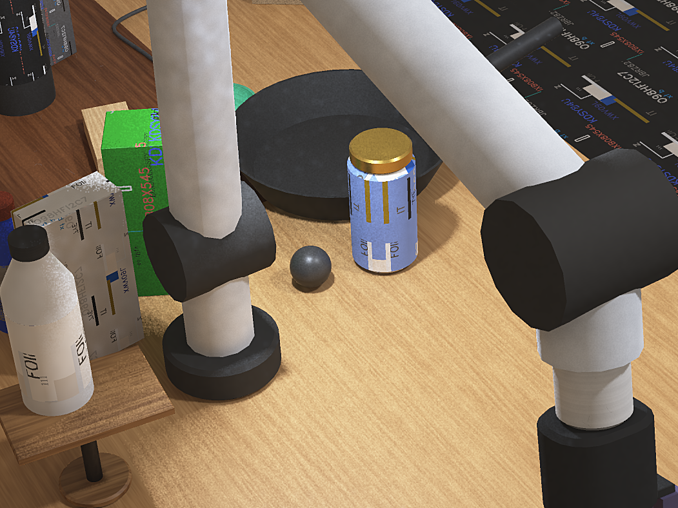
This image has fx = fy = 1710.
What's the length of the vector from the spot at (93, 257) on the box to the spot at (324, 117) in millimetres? 440 millimeters
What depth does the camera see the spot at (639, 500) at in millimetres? 1018 millimeters
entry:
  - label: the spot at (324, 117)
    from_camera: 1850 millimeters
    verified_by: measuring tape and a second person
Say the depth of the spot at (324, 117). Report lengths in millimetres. 1850 millimeters
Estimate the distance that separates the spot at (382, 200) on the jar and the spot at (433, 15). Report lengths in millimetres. 550 millimeters
